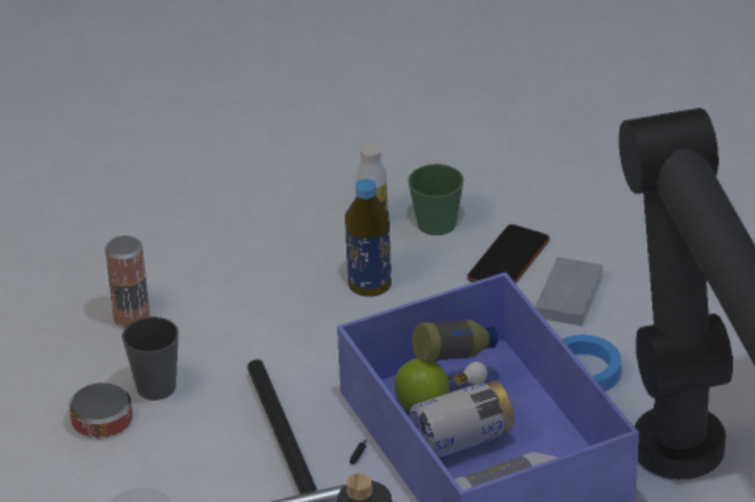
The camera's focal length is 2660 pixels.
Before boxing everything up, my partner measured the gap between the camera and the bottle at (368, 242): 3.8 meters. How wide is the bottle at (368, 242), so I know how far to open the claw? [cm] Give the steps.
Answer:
Depth: about 380.0 cm, as given
Edge pixels: (347, 238), (389, 236)
Apparent span = sqrt((389 - 347)^2 + (238 - 236)^2) = 42 px
True span = depth * apparent span / focal length = 380.0 * 42 / 2660 = 6.0 cm
